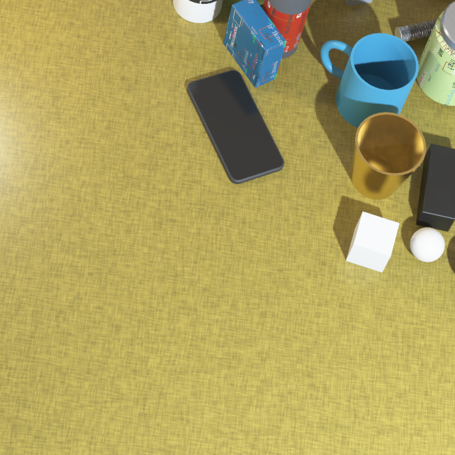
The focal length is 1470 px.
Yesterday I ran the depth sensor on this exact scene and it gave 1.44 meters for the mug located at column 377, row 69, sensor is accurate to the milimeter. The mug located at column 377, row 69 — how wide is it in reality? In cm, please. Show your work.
Distance ~ 144.0 cm (from the question)
Opposite edges: (339, 85), (417, 60)
Apparent size = sqrt((417 - 339)**2 + (85 - 60)**2) = 82 px
Physical size = distance * apparent size / focal length = 144.0 * 82 / 1470 = 8.0 cm
